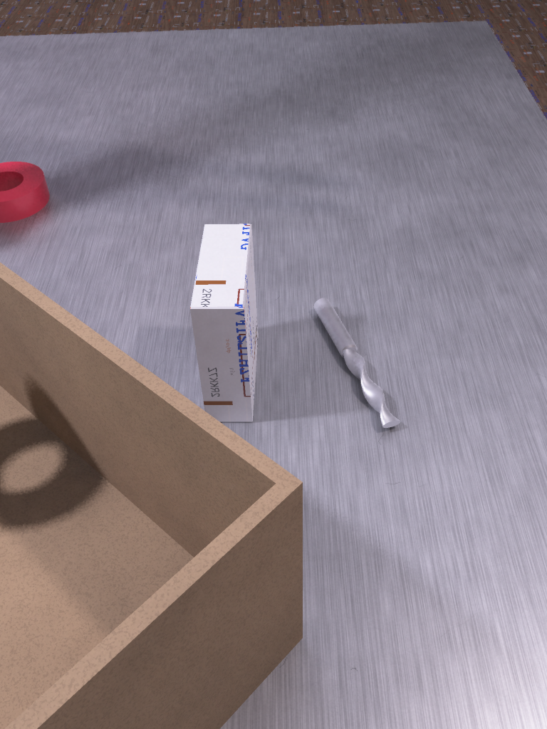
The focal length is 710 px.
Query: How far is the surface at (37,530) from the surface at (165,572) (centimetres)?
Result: approximately 7.3 cm
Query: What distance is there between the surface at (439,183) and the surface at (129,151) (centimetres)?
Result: approximately 28.2 cm
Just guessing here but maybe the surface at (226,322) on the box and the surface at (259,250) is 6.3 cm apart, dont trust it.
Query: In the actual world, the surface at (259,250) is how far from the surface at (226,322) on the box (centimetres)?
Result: approximately 18.9 cm
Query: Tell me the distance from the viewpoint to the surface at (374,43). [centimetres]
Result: approximately 82.2 cm
